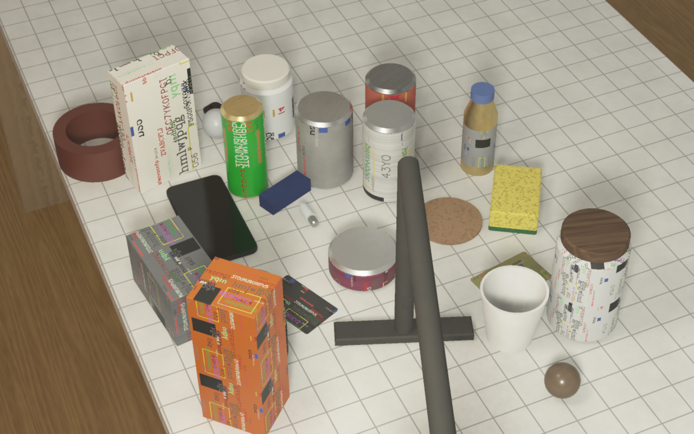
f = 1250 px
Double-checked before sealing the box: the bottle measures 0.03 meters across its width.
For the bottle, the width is 0.03 meters.
